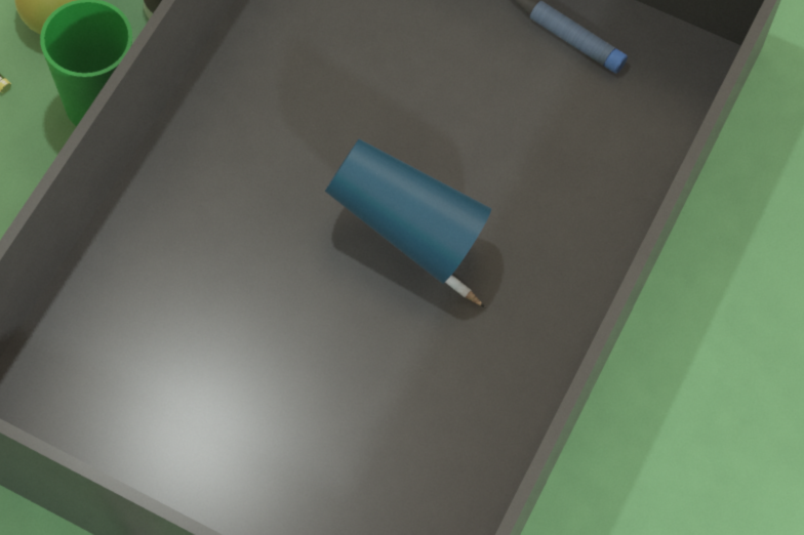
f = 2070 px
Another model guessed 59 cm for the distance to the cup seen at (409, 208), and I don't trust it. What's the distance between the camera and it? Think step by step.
Real span ≈ 5.5 cm
Opposite edges: (384, 237), (427, 174)
Span in pixels = √((427 − 384)² + (237 − 174)²) = 76 px
Depth = focal length × real span / span in pixels = 2070 × 5.5 / 76 = 149.8 cm
